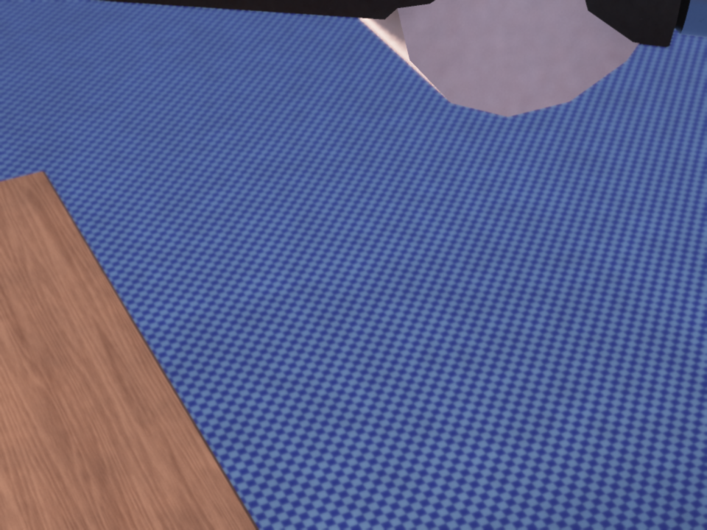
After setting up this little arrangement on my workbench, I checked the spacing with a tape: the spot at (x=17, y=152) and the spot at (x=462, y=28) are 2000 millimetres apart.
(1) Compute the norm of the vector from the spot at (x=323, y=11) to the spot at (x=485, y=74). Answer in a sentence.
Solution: Measured point to point, the spot at (x=323, y=11) and the spot at (x=485, y=74) are 52 millimetres apart.
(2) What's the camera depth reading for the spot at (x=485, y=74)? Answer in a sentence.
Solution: The spot at (x=485, y=74) is at a depth of 317 millimetres.
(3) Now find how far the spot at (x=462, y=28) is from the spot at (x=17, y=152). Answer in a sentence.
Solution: A string stretched from the spot at (x=17, y=152) to the spot at (x=462, y=28) would measure 2000 millimetres.
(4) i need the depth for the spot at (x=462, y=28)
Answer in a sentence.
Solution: The z-distance from the camera to the spot at (x=462, y=28) is 307 millimetres.
